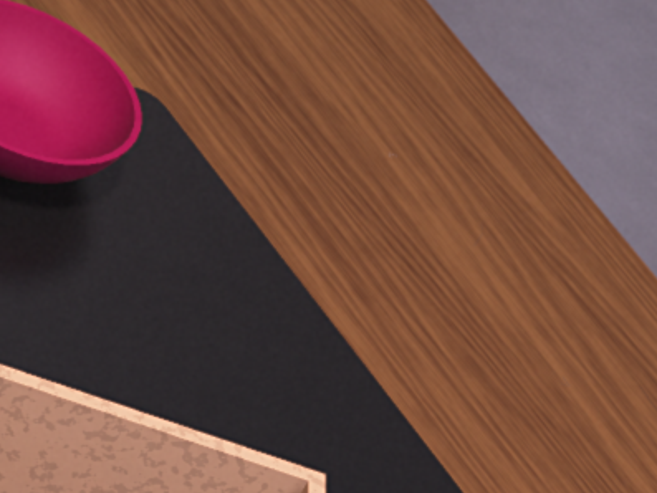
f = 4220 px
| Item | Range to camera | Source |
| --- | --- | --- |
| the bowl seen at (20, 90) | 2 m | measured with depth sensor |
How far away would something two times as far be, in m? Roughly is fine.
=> 4 m.
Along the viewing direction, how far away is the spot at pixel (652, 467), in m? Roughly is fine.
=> About 2 m.
